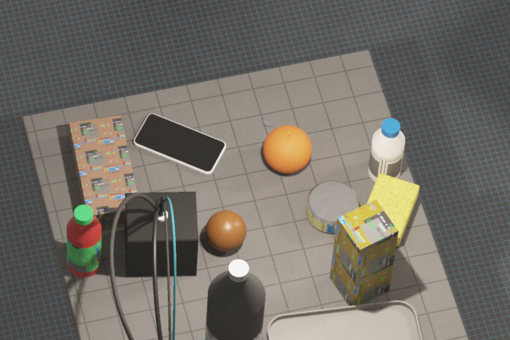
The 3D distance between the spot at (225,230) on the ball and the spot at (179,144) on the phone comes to 22 centimeters.
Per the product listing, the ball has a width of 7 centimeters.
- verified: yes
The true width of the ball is 7 centimeters.
